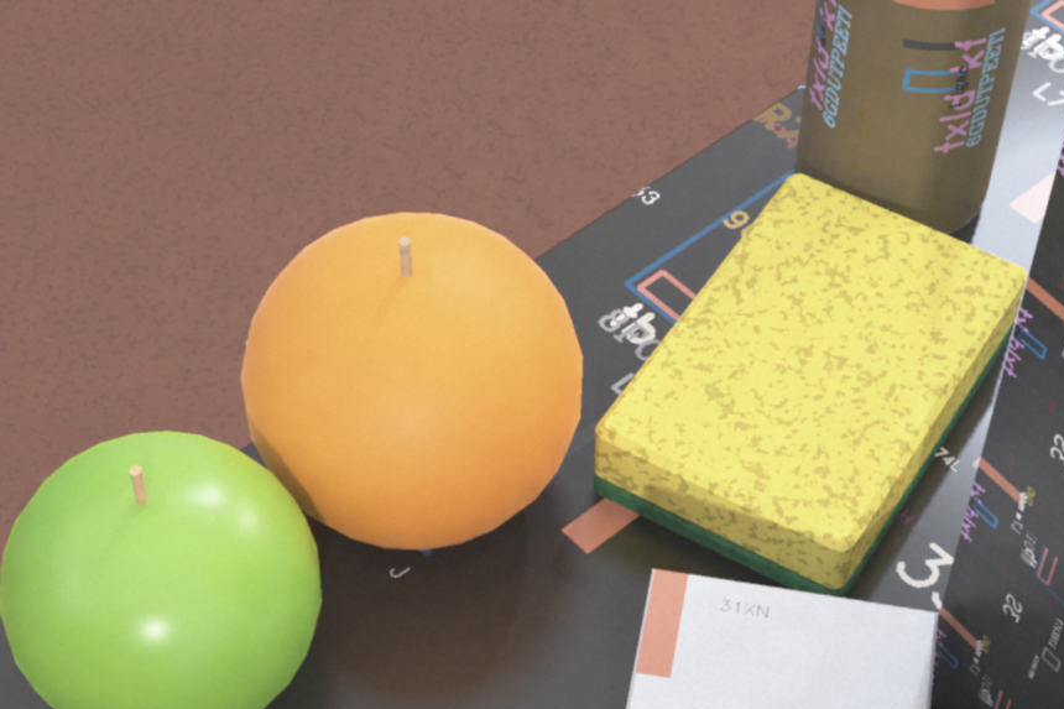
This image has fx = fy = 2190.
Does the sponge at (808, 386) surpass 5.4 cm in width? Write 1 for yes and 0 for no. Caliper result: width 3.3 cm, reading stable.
0

